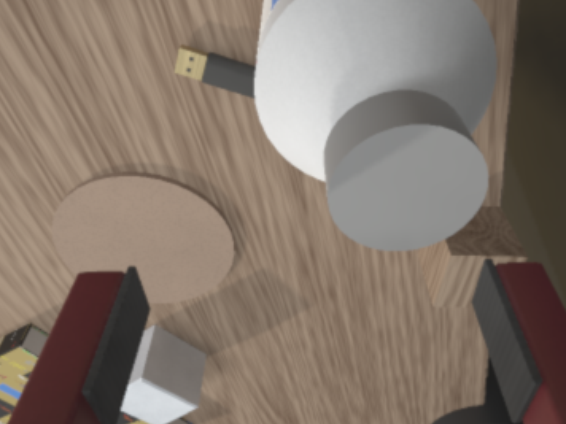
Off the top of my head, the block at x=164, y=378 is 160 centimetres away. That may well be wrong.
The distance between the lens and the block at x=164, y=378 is 32 centimetres.
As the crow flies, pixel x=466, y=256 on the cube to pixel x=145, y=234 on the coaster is 17 centimetres.
